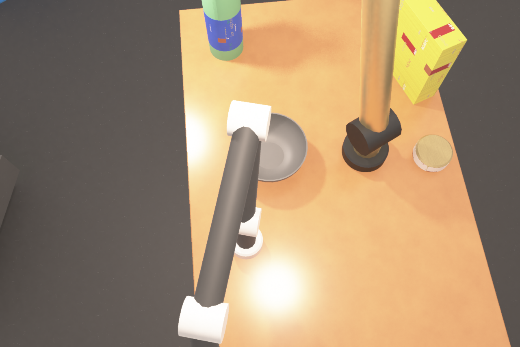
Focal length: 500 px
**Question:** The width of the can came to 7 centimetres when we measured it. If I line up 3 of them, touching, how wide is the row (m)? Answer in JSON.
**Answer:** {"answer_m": 0.21}

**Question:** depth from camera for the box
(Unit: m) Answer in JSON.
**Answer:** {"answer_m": 0.903}

